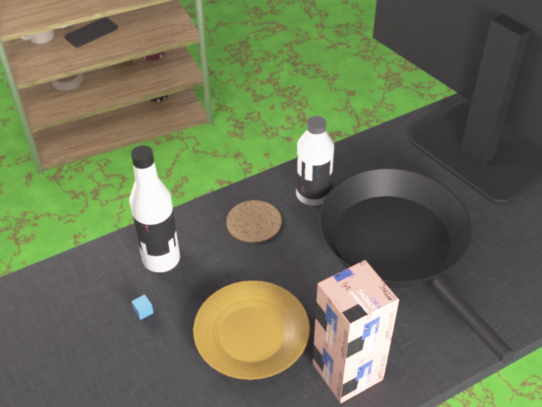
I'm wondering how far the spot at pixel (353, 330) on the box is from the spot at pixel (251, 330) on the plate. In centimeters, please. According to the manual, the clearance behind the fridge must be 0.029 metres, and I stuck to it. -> 24.5 centimetres.
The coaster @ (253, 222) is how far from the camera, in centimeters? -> 126.8 centimetres.
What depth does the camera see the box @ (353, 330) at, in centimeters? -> 92.2 centimetres.
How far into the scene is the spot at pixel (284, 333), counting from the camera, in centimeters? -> 112.3 centimetres.
